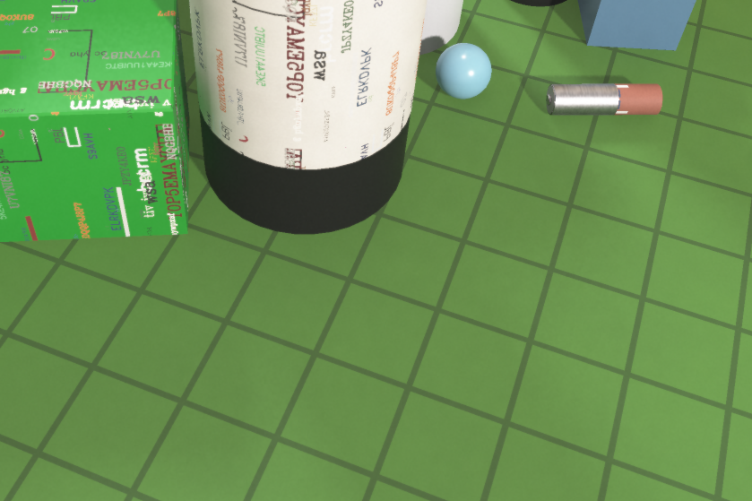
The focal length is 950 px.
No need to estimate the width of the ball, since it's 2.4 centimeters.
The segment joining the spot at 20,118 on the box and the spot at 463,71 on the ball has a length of 19.2 centimeters.
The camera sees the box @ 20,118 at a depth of 32.4 centimeters.
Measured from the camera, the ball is 41.6 centimeters away.
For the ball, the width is 2.4 centimeters.
